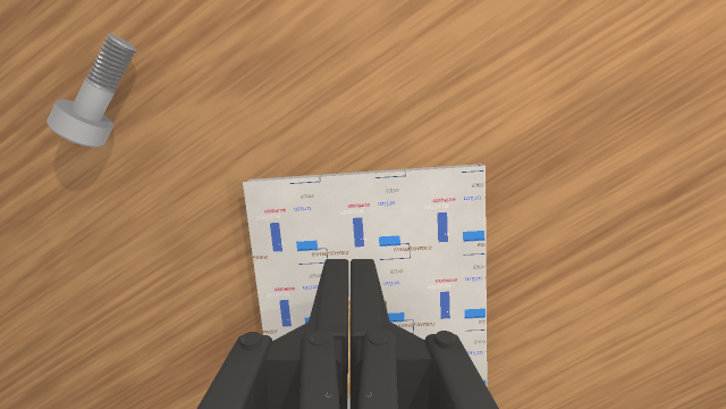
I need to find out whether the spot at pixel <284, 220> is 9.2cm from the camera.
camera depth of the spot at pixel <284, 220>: 25.3cm.
